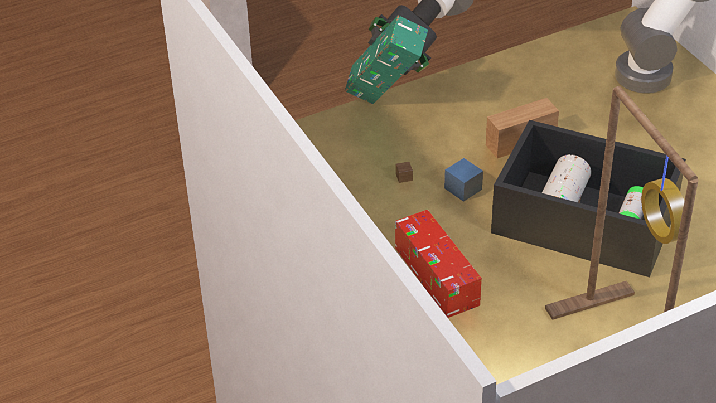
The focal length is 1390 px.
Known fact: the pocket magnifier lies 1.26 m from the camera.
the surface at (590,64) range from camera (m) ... 2.95
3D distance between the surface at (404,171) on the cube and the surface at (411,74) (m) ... 1.84
